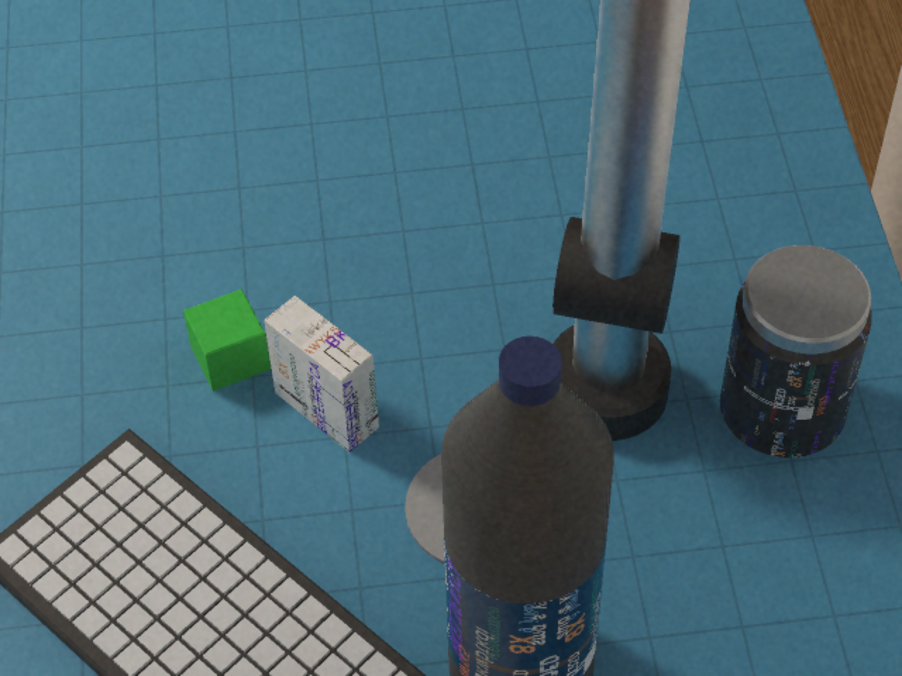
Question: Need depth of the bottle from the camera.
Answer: 921 millimeters

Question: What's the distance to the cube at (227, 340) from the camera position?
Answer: 1235 millimeters

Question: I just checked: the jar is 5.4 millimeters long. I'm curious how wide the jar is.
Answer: 81 millimeters

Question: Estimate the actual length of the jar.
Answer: That 5.4 millimeters doesn't fit this picture. I'd estimate 143 millimeters.

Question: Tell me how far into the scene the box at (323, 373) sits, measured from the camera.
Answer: 1179 millimeters

